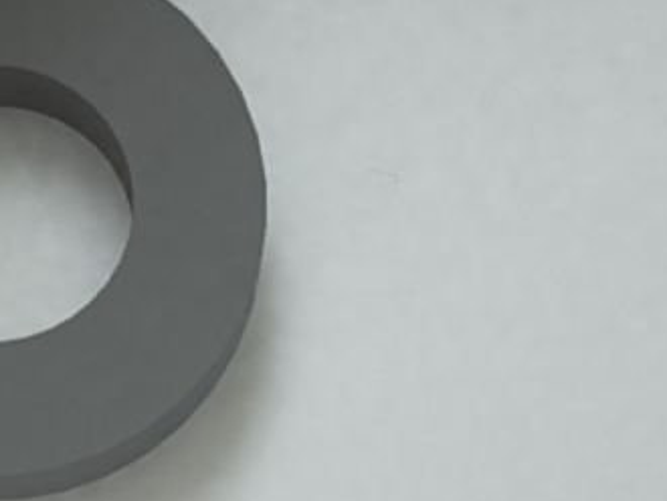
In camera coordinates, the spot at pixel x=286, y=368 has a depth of 42 cm.
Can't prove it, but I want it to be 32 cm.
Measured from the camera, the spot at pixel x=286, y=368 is 42 cm away.
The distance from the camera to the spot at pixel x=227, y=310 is 41 cm.
